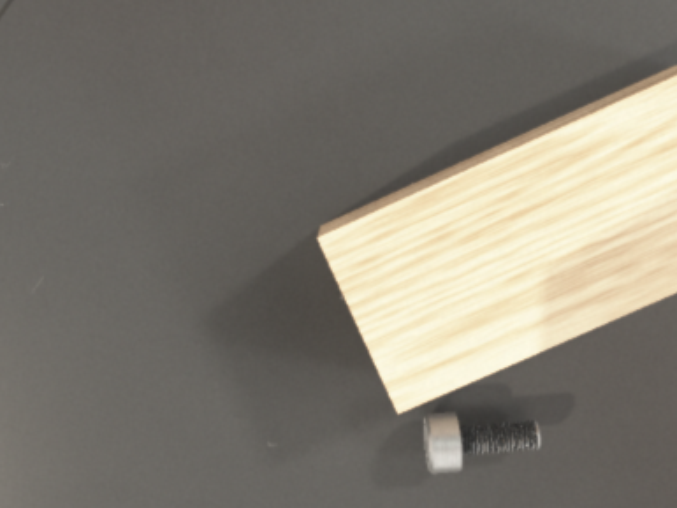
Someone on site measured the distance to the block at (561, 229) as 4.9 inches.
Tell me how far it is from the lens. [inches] 4.9
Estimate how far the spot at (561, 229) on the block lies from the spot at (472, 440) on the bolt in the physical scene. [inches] 1.8
